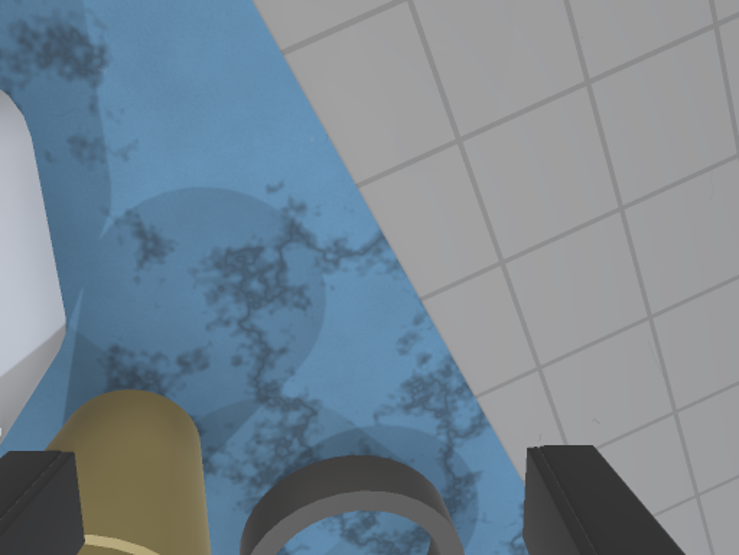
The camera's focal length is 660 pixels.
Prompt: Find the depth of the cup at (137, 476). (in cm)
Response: About 19.4 cm.

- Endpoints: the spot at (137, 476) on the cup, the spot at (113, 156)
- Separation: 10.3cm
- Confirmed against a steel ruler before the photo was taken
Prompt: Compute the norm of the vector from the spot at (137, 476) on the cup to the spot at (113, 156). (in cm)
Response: It comes to 10.3 cm.

